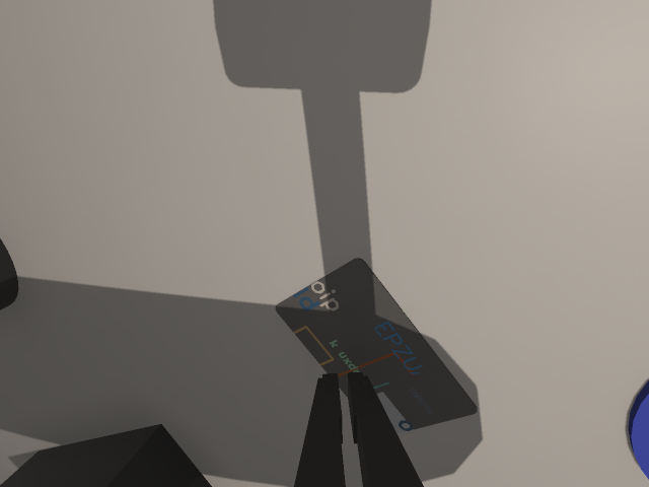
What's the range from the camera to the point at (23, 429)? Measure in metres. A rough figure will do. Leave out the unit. 0.36
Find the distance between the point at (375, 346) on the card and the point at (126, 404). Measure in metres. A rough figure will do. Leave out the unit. 0.2
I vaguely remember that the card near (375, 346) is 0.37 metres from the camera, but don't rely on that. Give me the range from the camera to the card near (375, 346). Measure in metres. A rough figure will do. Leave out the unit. 0.17
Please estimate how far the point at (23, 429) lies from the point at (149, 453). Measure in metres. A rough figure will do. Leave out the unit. 0.2
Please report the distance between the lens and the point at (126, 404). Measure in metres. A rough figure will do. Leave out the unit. 0.28
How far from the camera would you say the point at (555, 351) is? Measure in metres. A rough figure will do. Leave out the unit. 0.15
